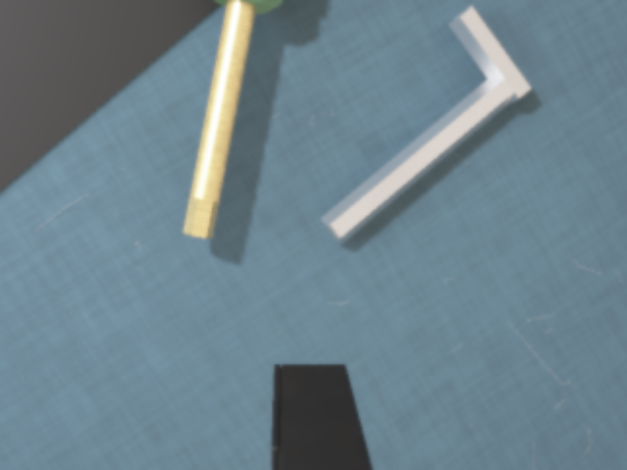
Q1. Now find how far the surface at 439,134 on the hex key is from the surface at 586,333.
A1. Looks like 7.9 cm.

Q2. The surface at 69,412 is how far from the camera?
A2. Its depth is about 26.1 cm.

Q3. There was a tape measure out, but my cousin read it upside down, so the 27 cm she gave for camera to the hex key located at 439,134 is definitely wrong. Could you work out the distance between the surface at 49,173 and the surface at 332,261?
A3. I'd say 8.2 cm.

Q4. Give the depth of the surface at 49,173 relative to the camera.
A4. Close to 25.9 cm.

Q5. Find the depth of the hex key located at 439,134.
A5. About 27.4 cm.

